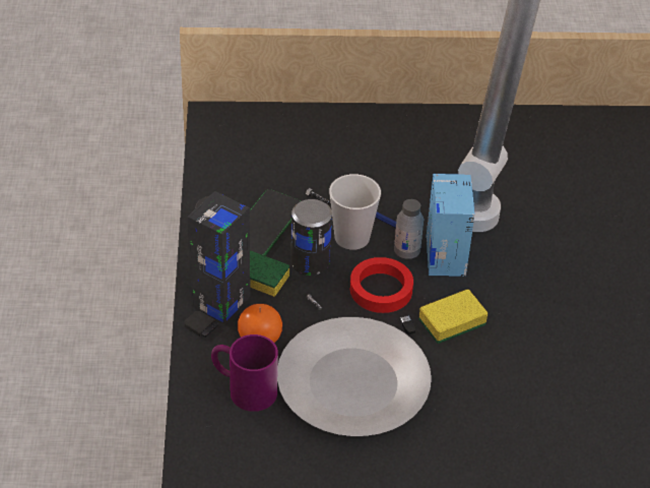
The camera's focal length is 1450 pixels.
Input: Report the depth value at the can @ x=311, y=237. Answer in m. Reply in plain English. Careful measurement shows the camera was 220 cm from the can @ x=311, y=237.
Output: 2.2 meters, going by the figure you gave.
